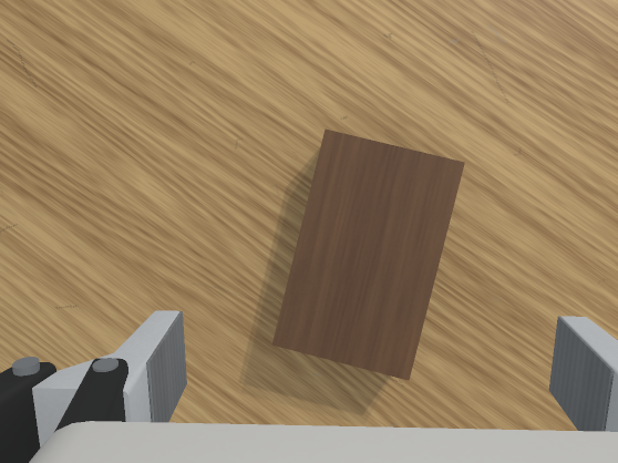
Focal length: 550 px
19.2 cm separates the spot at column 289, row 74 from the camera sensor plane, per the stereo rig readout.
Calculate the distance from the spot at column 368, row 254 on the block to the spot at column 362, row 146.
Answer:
I get 3.3 cm.
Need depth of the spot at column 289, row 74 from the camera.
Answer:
19.2 cm.
